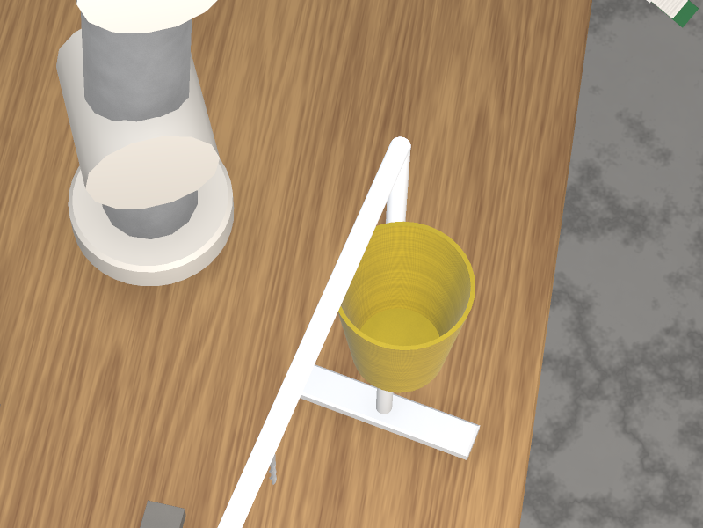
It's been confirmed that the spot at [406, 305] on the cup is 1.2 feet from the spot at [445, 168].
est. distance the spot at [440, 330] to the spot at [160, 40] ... 0.8 feet
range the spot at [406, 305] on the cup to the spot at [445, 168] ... 1.2 feet
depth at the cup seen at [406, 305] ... 3.9 feet
